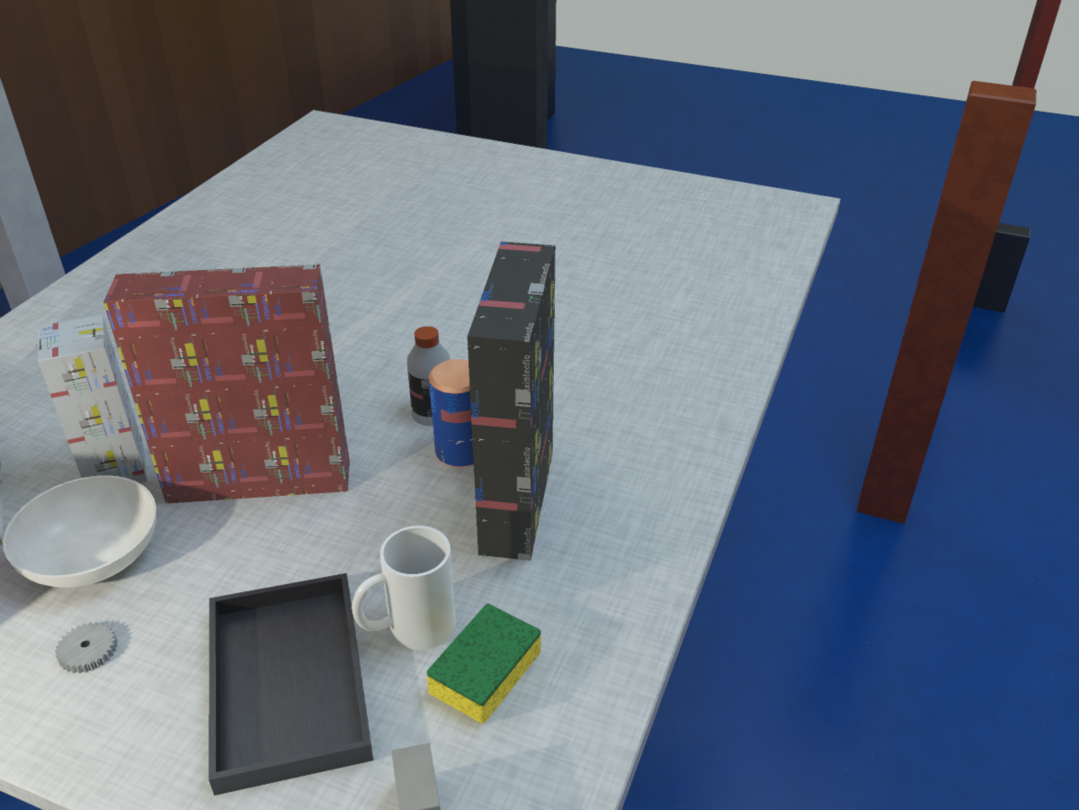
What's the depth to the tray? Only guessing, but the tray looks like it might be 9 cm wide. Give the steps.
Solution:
Actual span ≈ 14.2 cm
Endpoints: (208, 694), (360, 672)
Span in pixels = sqrt((360 - 208)^2 + (694 - 672)^2) = 154 px
Focal length ≈ 1010 px
Depth = focal length * actual span / span in pixels = 1010 * 14.2 / 154 = 93.1 cm
